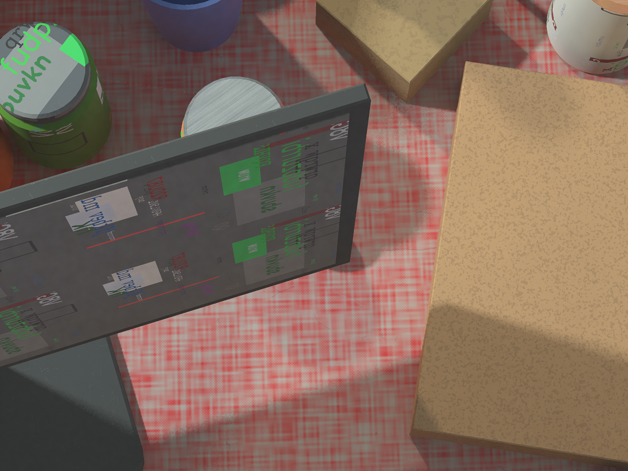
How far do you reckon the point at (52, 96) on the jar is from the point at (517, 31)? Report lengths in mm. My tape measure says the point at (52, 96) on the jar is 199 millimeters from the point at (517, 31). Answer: 199 millimeters
